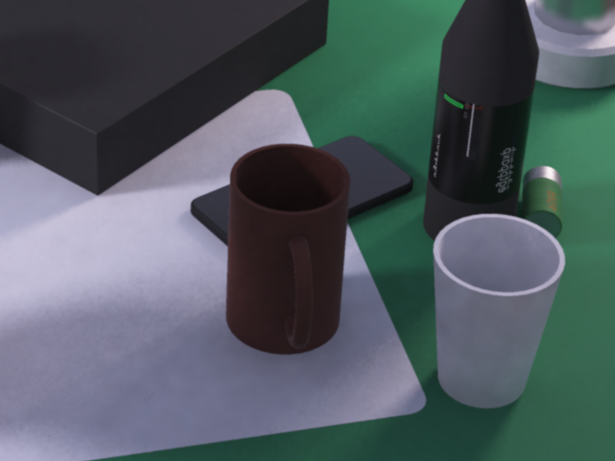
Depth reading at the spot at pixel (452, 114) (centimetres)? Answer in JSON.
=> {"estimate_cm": 121.3}
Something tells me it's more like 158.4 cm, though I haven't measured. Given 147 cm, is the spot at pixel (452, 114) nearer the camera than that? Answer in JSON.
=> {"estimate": true}
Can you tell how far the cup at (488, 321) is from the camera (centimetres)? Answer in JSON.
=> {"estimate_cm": 110.2}
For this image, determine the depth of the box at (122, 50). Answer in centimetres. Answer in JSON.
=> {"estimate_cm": 134.6}
